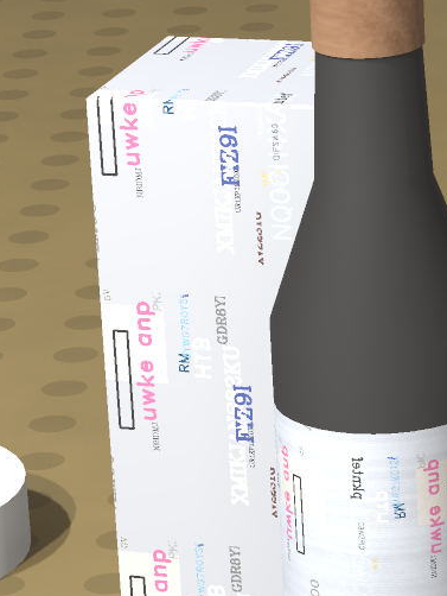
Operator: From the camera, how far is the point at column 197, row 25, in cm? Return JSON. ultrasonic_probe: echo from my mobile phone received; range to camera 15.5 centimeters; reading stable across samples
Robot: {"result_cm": 184.6}
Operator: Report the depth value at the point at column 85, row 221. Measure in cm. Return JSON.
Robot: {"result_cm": 155.2}
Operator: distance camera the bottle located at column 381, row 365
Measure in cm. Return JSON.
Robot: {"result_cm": 97.5}
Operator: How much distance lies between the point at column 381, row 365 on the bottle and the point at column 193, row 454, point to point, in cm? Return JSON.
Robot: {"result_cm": 10.5}
